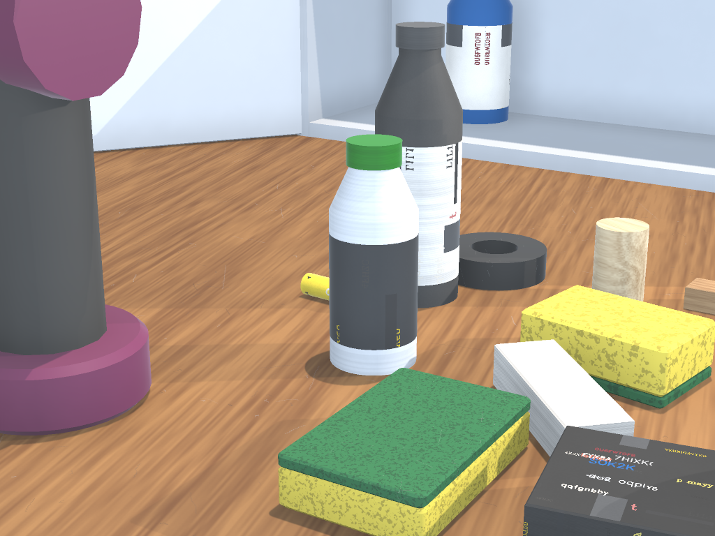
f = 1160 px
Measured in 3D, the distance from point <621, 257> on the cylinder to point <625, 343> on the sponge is 14 cm.
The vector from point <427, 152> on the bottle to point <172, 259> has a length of 22 cm.
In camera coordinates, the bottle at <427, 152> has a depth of 70 cm.
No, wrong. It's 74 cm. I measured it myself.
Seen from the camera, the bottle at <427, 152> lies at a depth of 74 cm.
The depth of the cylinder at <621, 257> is 77 cm.
